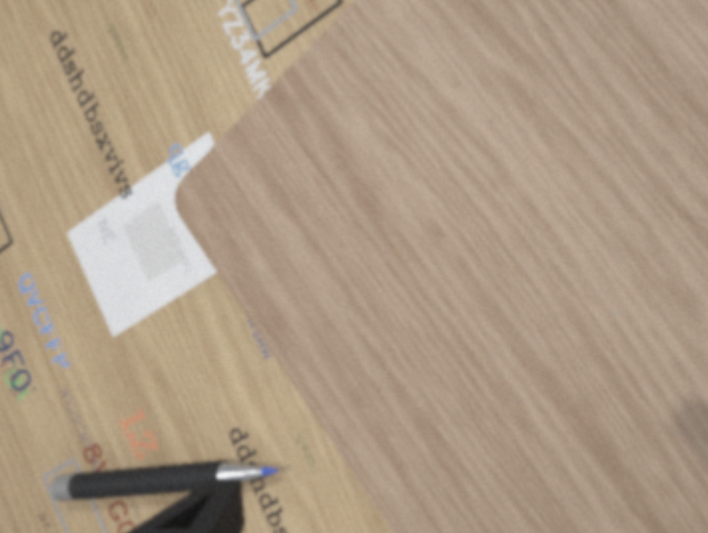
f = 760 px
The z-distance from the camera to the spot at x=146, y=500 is 31 cm.
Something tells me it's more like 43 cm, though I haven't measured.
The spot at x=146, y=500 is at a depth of 31 cm.
